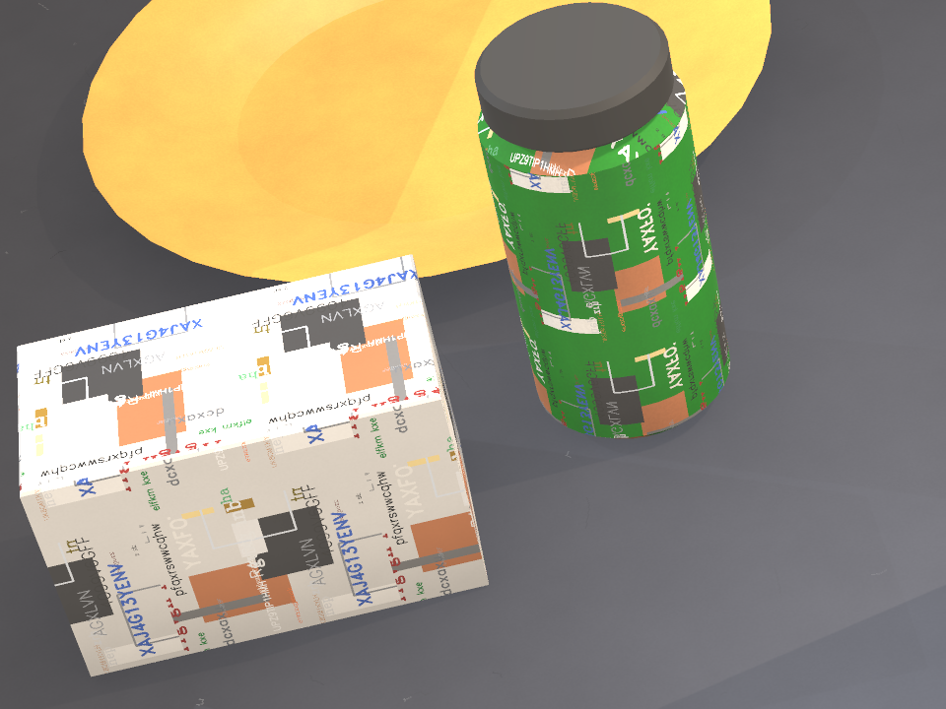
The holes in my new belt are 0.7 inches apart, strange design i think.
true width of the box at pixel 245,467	4.9 inches
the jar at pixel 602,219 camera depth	32.2 inches
